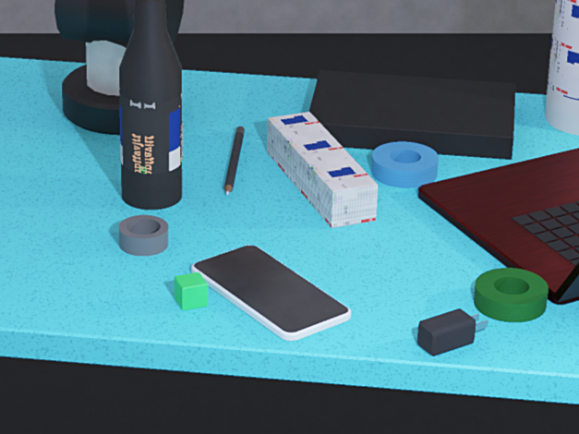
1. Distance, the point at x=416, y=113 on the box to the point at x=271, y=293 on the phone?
around 0.38 m
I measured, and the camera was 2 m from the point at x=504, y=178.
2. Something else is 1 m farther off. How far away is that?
3 m
